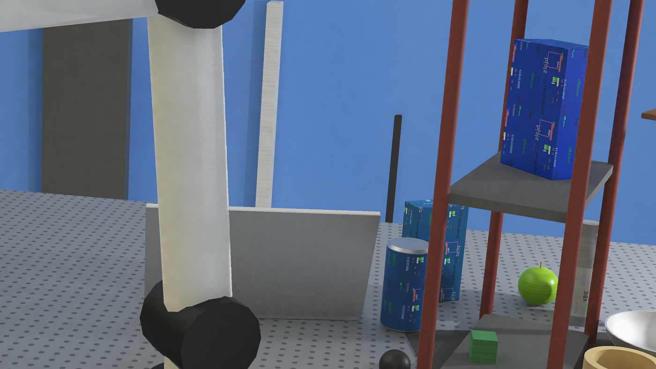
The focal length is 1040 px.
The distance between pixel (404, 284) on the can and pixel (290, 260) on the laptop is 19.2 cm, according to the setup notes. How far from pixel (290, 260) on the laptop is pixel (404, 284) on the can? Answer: 19.2 cm
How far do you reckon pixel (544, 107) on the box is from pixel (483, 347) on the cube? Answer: 37.6 cm
